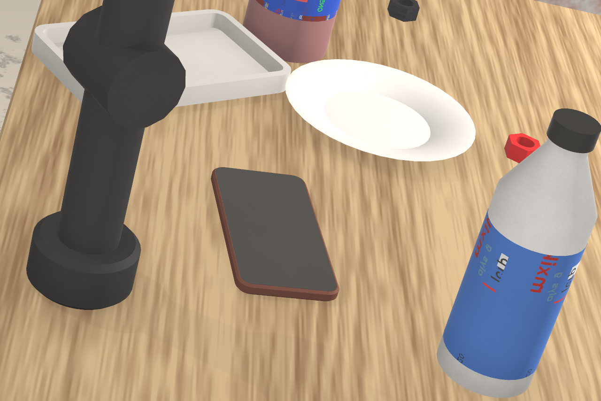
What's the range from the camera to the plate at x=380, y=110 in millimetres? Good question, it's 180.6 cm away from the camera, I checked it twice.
1806
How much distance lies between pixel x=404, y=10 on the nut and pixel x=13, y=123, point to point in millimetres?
629
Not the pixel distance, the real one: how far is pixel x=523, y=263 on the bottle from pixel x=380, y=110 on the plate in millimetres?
508
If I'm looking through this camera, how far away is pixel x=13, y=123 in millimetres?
1598
